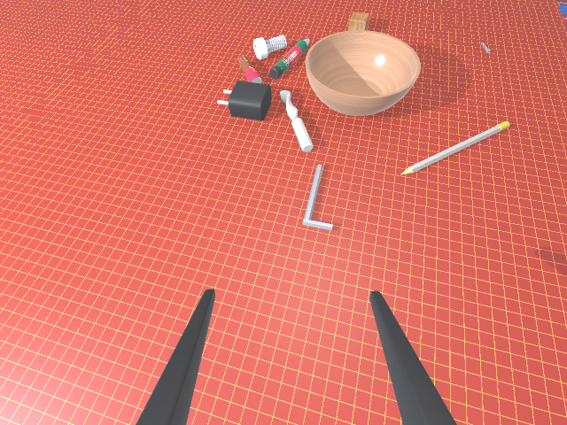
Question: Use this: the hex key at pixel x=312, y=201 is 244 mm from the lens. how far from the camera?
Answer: Depth: 244 mm.

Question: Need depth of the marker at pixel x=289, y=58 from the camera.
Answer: The camera is 335 mm from the marker at pixel x=289, y=58.

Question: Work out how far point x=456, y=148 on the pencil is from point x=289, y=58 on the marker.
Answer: I get 201 mm.

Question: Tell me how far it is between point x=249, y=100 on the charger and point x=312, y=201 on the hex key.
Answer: 120 mm

